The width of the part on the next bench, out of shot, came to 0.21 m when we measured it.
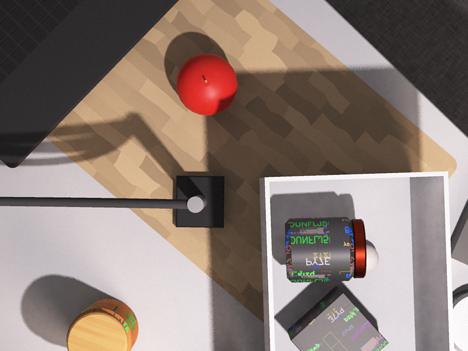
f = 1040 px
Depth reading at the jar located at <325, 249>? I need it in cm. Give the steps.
Physical span ≈ 9.6 cm
Opposite edges: (285, 250), (365, 248)
Span in the image = √((365 - 285)² + (250 - 248)²) = 80 px
Distance from the camera = focal length · physical span / span in the image = 1040 · 9.6 / 80 = 124.8 cm
